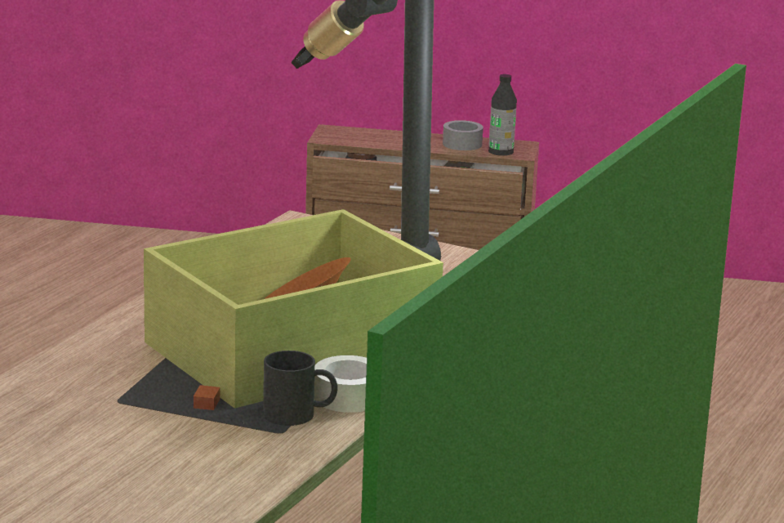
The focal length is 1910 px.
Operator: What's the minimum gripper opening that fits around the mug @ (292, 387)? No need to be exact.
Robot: About 11 cm.
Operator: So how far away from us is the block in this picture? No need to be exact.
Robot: About 300 cm.
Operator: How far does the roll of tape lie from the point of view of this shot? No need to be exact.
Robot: About 301 cm.
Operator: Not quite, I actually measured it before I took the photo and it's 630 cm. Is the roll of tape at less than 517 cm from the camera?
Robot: No.
